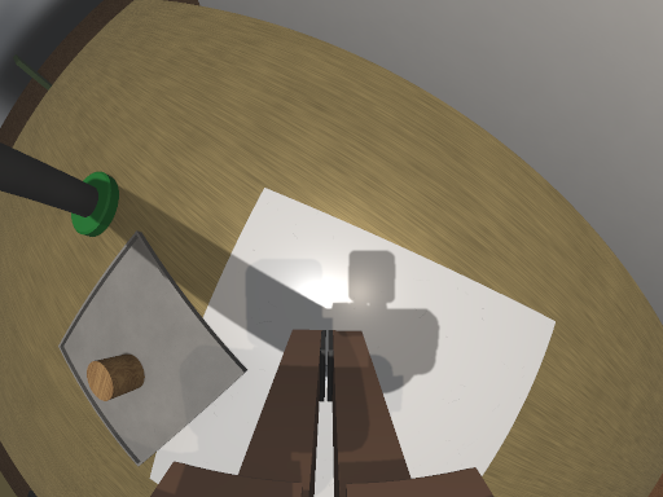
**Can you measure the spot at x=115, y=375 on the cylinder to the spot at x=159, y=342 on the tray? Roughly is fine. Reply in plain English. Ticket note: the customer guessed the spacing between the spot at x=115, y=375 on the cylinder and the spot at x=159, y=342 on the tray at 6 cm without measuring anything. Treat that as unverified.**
Roughly 7 cm.

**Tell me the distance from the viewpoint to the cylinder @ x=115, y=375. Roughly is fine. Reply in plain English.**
It's roughly 21 cm from the lens.

